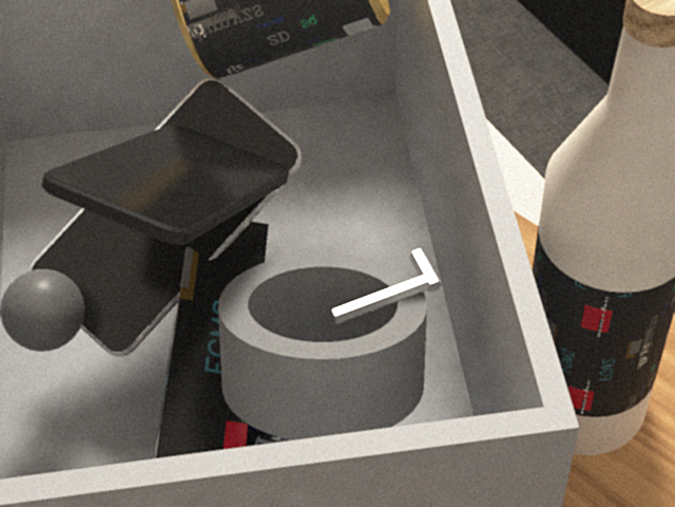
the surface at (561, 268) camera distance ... 25 inches
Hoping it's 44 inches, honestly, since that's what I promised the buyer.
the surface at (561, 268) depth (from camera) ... 25 inches
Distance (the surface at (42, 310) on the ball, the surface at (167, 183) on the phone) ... 4.2 inches
